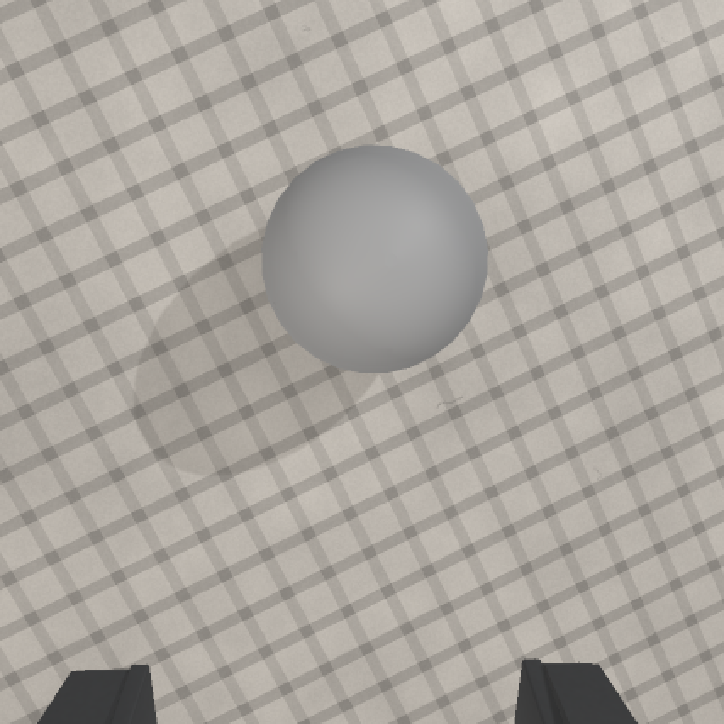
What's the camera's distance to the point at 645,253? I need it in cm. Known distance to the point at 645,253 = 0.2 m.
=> 20 cm.
